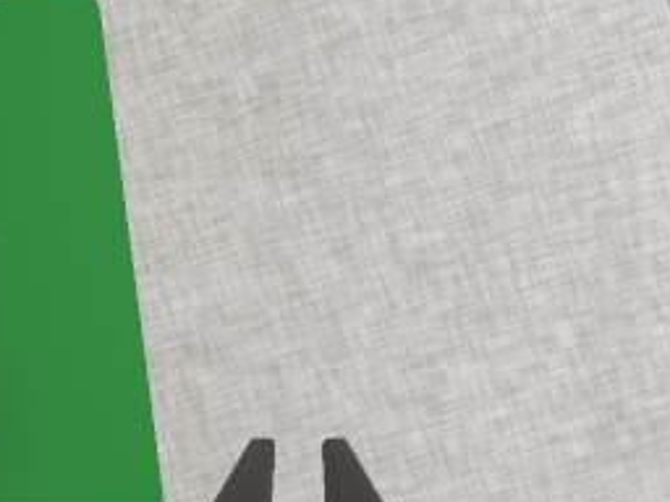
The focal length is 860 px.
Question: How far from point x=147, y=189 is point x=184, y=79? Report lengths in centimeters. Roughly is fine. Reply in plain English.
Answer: My estimate is 5 centimeters.

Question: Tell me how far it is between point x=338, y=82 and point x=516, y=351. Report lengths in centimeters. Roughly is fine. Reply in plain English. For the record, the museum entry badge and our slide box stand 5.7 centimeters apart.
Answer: Just about 13 centimeters.

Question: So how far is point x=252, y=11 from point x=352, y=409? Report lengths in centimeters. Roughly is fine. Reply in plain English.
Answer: Close to 16 centimeters.

